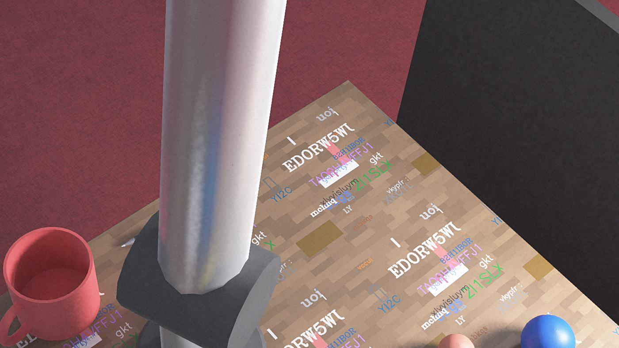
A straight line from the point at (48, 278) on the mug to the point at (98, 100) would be 1.03 meters long.
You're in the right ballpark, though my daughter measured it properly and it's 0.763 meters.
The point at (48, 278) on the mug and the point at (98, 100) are 0.763 meters apart.
